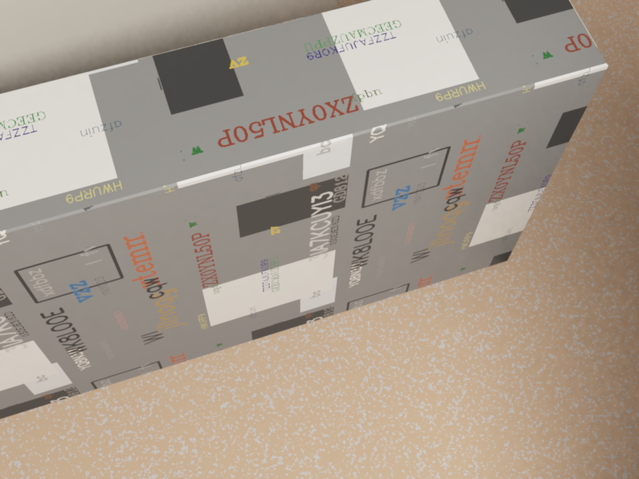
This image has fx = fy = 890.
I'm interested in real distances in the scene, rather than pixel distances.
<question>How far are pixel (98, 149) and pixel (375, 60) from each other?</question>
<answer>10.5 centimeters</answer>
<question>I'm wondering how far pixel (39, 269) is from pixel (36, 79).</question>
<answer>14.8 centimeters</answer>
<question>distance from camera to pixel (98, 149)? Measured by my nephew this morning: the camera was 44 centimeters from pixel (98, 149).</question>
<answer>44 centimeters</answer>
